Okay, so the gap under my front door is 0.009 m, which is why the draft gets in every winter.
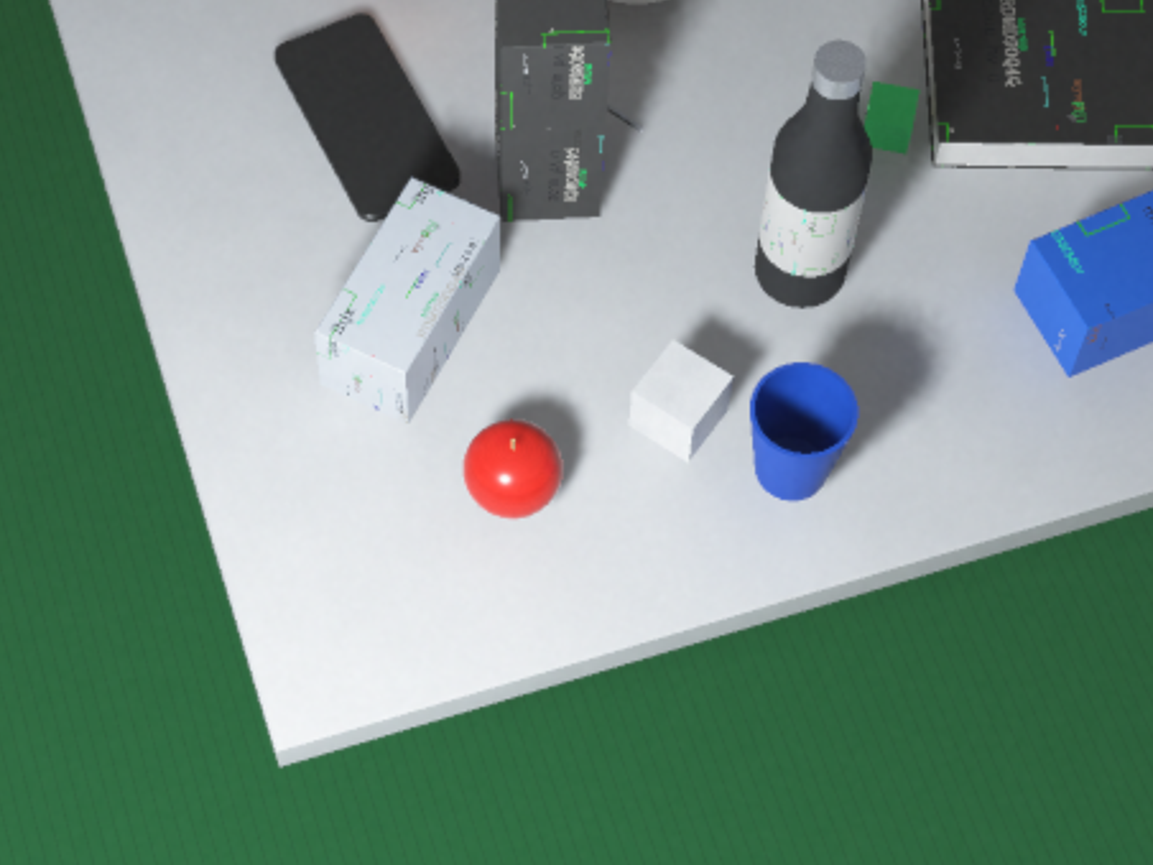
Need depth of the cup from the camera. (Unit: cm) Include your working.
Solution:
True size ≈ 6.5 cm
Opposite edges: (753, 431), (853, 431)
Size in the image = 853 - 753 = 100 px
Focal length ≈ 2710 px
Depth = focal length · true size / size in the image = 2710 · 6.5 / 100 = 176.2 cm
